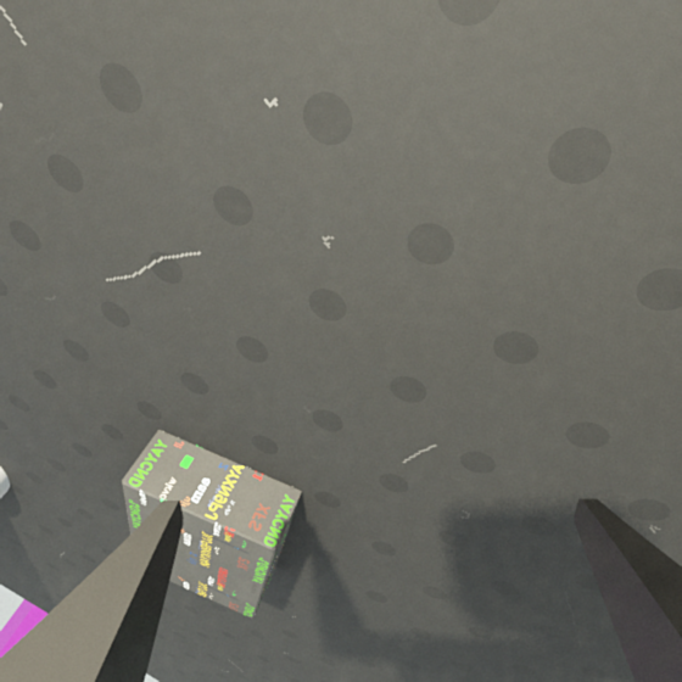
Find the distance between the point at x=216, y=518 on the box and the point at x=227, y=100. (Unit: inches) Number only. 6.4
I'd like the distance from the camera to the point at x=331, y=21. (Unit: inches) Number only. 4.4
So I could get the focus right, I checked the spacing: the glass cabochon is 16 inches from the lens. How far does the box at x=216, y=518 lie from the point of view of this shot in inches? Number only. 8.8
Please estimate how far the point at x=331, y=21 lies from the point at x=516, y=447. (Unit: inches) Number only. 5.3
